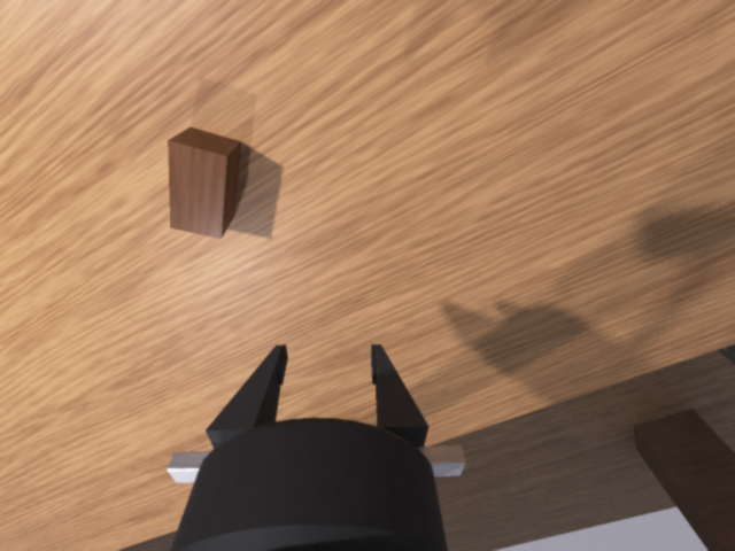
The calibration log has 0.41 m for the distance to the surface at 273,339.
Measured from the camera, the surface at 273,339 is 0.41 m away.
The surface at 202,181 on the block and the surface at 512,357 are 0.428 m apart.
